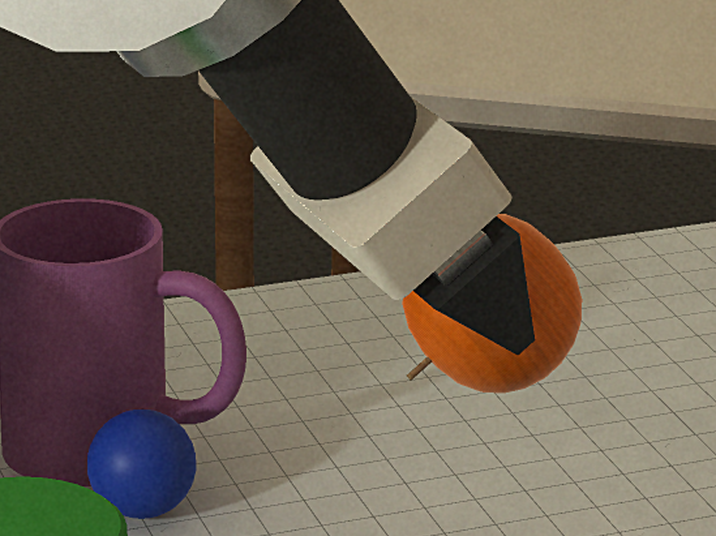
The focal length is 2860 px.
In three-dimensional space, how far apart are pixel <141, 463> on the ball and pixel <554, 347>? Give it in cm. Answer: ~20 centimetres
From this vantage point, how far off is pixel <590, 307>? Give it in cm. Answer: ~131 centimetres
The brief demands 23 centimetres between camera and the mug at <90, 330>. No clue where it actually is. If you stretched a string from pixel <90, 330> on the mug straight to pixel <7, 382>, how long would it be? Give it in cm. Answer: ~5 centimetres
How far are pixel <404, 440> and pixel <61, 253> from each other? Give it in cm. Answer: ~16 centimetres
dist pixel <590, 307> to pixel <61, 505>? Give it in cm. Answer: ~49 centimetres
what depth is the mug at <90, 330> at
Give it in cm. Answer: ~112 centimetres
